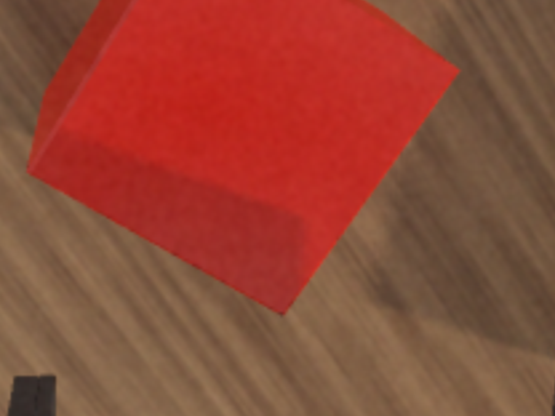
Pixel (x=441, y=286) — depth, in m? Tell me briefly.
Somewhere near 0.22 metres.

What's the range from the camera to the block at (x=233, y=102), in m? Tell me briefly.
The block at (x=233, y=102) sits about 0.15 metres away.

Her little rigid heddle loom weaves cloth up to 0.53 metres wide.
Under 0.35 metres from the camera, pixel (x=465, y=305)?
Yes

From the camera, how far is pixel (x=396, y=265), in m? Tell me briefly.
Estimated at 0.21 metres.

